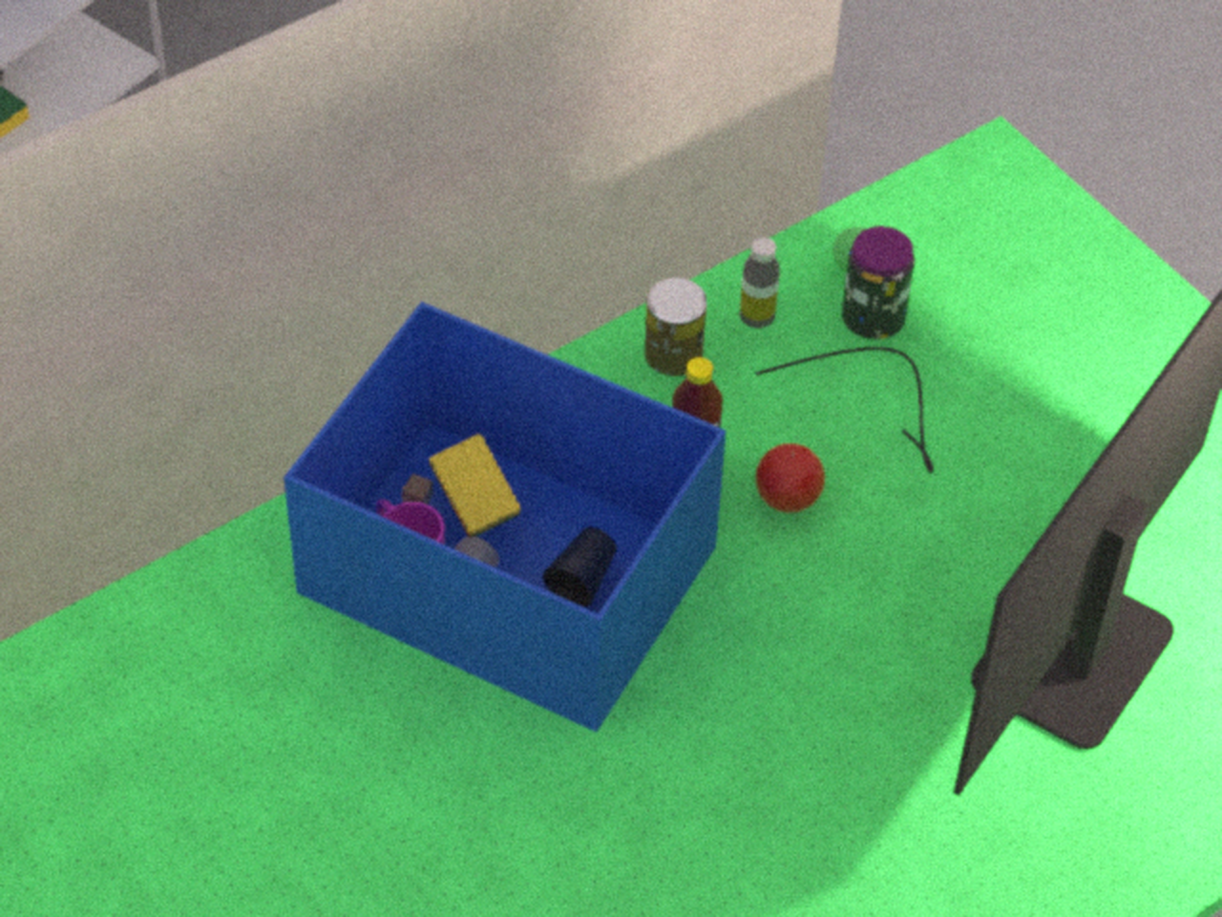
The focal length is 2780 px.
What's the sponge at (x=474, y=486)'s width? 0.07 meters.
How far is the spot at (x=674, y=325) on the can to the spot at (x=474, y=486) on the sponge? 0.34 meters.
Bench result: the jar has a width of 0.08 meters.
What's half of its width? 0.04 meters.
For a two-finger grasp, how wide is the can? 0.07 meters.
